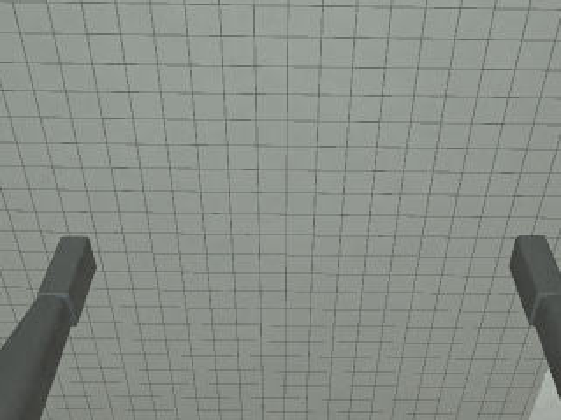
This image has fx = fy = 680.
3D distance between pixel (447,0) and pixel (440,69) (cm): 4.6
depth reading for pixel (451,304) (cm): 56
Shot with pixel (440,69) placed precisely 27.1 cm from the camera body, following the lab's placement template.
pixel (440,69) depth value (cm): 27.1
